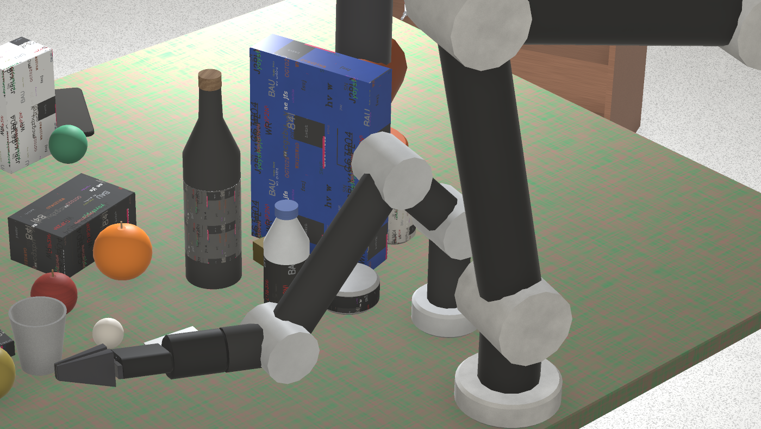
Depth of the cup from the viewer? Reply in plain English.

Close to 2.74m.

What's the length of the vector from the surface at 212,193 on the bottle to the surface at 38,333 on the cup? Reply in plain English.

approx 0.31m

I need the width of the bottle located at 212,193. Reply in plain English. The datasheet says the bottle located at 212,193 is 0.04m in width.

Based on your figure, 0.04m.

